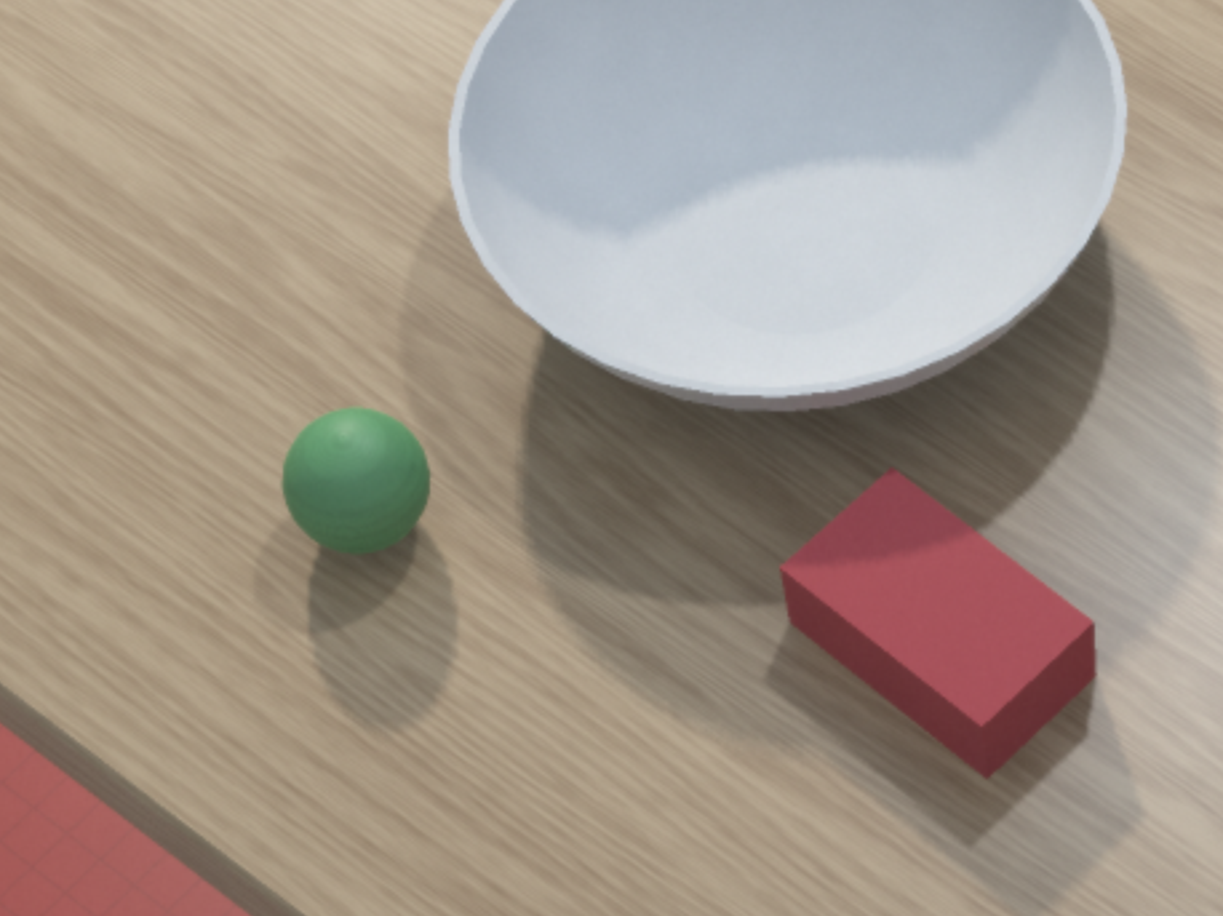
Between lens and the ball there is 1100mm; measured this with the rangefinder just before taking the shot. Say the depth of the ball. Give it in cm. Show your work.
Distance from the camera = 110.0 cm (from the question)
No estimate is needed, so the answer is 110.0 cm.
